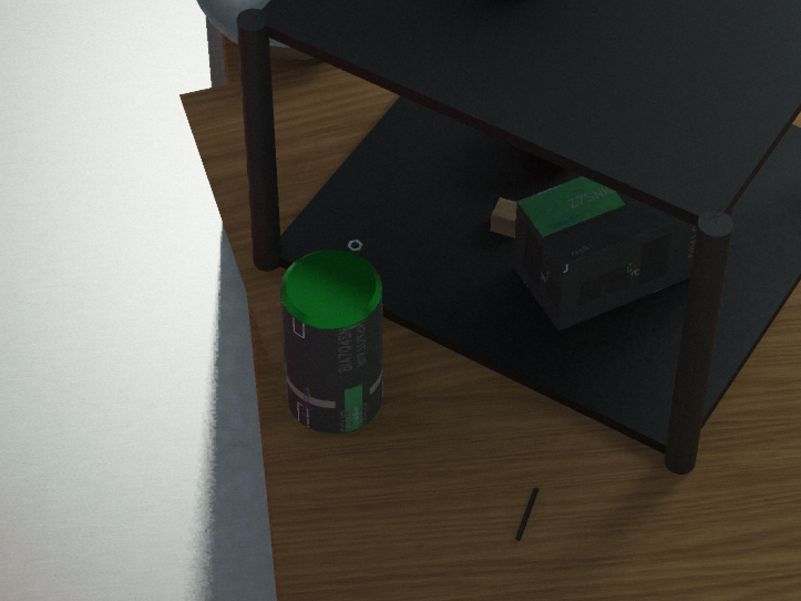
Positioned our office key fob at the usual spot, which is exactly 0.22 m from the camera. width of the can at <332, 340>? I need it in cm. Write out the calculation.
Distance ≈ 155.0 cm
Endpoints: (283, 342), (382, 340)
Span in pixels = √((382 - 283)² + (342 - 340)²) = 99 px
Focal length ≈ 2380 px
Real span = distance · span in pixels / focal length = 155.0 · 99 / 2380 = 6.4 cm
